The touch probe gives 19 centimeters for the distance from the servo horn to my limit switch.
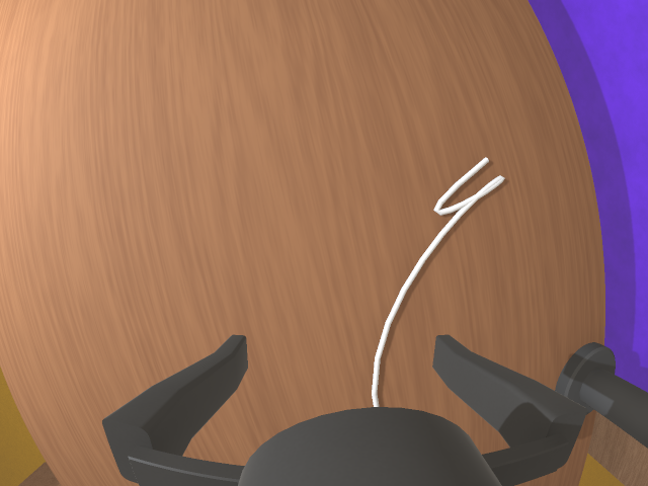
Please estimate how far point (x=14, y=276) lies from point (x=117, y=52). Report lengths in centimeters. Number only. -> 28.3
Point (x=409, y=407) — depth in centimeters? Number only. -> 25.8
